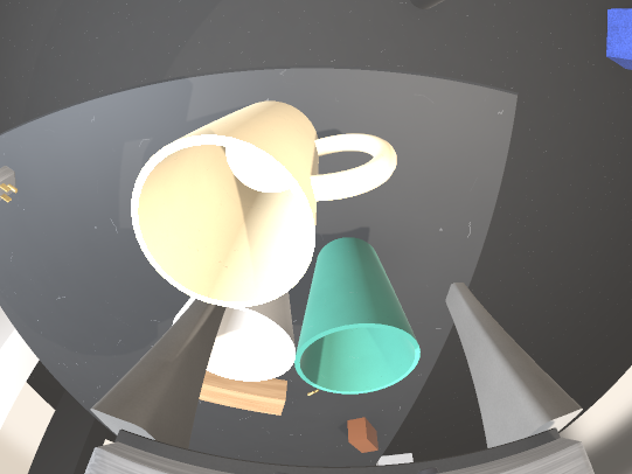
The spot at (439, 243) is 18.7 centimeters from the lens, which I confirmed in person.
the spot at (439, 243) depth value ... 18.7 centimeters
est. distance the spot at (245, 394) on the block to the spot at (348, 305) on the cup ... 19.7 centimeters
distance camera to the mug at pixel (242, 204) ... 14.7 centimeters
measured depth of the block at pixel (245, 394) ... 25.3 centimeters
